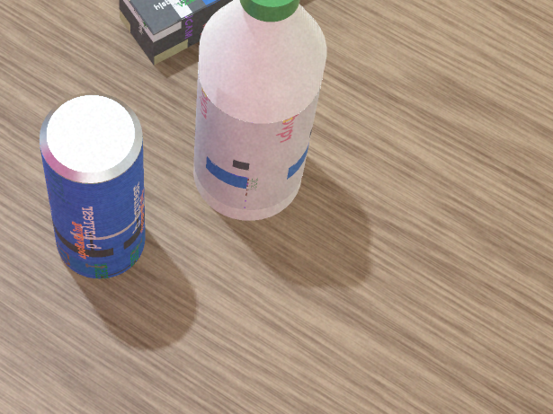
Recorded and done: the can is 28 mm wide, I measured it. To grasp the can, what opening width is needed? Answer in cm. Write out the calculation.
Physical span ≈ 2.8 cm (given)
There's nothing to calculate: the width is 2.8 cm.
